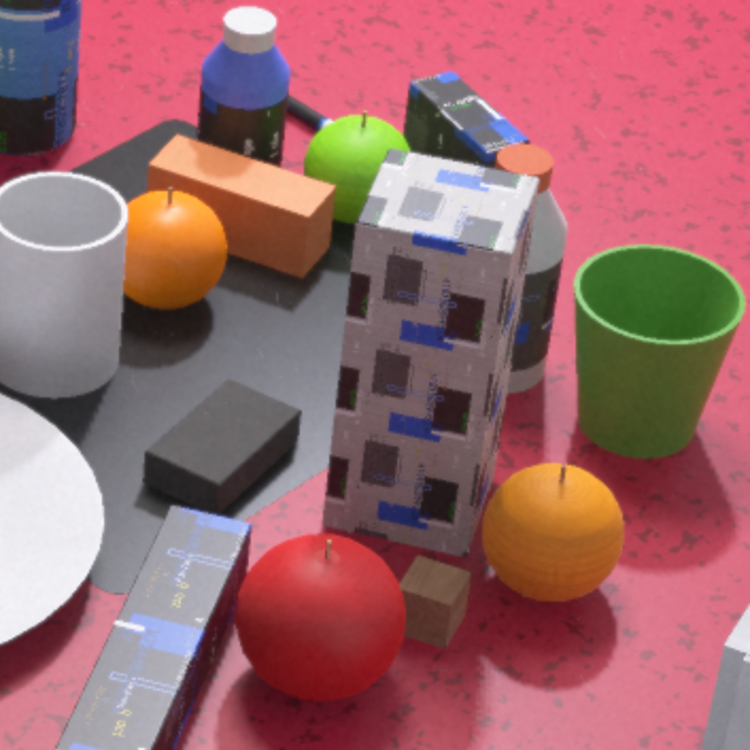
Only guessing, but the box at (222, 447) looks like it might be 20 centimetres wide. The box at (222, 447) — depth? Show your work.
Actual span ≈ 5.2 cm
Edges: (190, 412), (254, 481)
Span in pixels = √((254 − 190)² + (481 − 412)²) = 94 px
Focal length ≈ 3390 px
Depth = focal length × actual span ÷ span in pixels = 3390 × 5.2 ÷ 94 = 187.5 cm
